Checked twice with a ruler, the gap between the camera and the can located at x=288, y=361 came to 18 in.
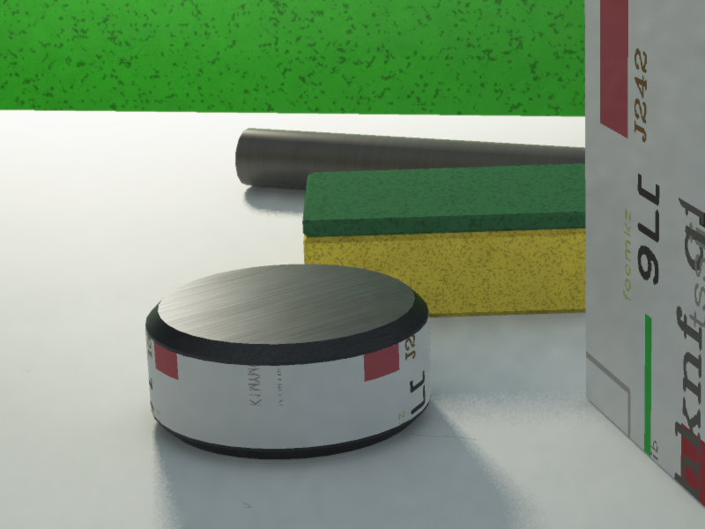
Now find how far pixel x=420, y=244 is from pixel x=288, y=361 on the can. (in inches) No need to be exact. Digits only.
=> 4
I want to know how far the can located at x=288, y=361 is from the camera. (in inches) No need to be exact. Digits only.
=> 18
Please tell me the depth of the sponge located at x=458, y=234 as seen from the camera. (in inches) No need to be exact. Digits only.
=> 22
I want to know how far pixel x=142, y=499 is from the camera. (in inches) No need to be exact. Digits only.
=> 18
